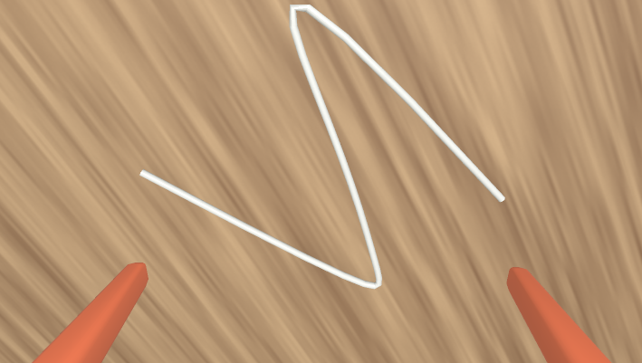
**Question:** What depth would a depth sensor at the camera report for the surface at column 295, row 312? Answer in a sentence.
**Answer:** The camera depth at the surface at column 295, row 312 is 22.4 centimeters.

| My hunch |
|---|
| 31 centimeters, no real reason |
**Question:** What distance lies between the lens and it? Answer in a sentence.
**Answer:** Along the camera's viewing axis, the surface at column 295, row 312 is 22.4 centimeters out.

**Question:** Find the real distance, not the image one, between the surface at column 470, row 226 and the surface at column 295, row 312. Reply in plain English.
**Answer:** Straight-line distance, the surface at column 470, row 226 to the surface at column 295, row 312: 9.5 centimeters.

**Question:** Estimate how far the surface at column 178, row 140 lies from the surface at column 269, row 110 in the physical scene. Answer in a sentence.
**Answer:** The 3D distance between the surface at column 269, row 110 and the surface at column 178, row 140 comes to 4.1 centimeters.

